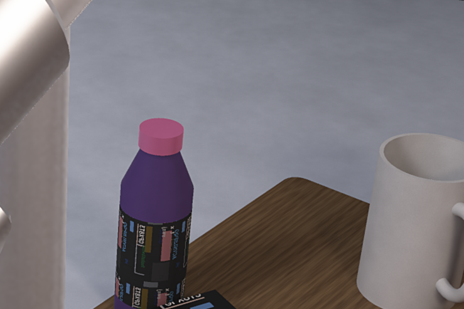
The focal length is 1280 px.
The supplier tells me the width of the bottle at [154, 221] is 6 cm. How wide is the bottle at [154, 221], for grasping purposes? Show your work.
Physical size ≈ 6.0 cm (as stated)
There's nothing to calculate: the width is 6.0 cm.
